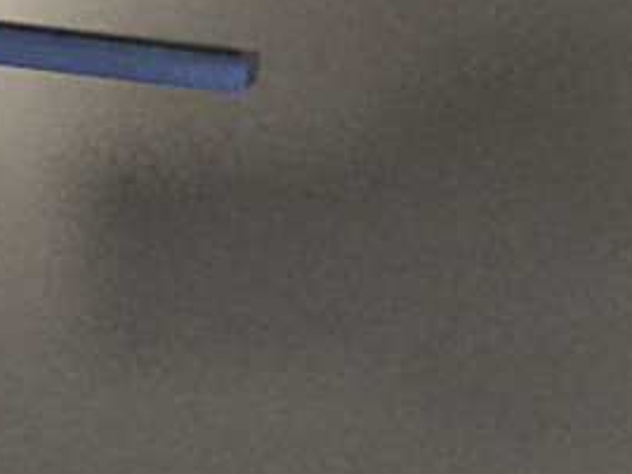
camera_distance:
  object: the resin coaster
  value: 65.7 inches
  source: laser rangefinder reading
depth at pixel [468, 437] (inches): 7.4
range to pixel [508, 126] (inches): 6.9
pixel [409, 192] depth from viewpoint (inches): 7
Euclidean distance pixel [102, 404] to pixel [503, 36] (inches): 2.4
